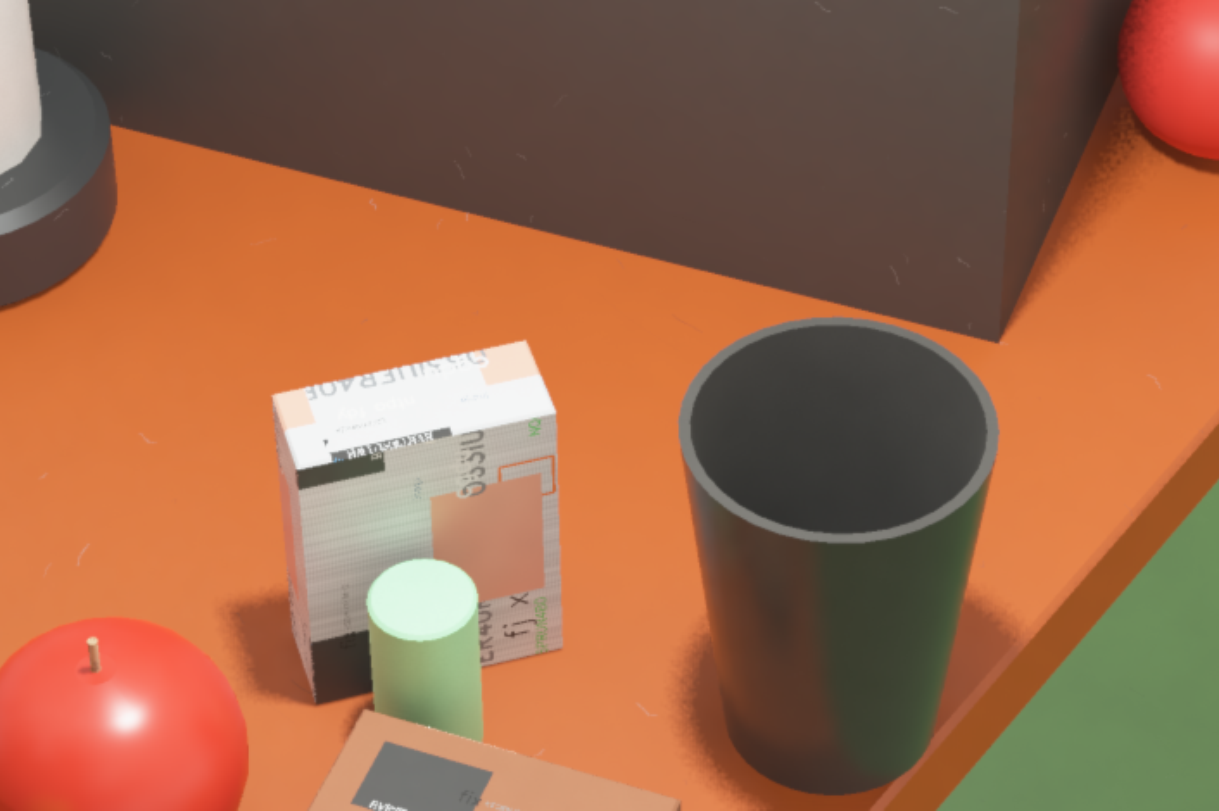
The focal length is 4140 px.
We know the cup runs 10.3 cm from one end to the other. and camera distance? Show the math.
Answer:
Real span ≈ 10.3 cm (your figure)
Edges: (761, 773), (864, 319)
Span in the image = √((864 − 761)² + (773 − 319)²) = 466 px
Depth = focal length × real span / span in the image = 4140 × 10.3 / 466 = 91.5 cm
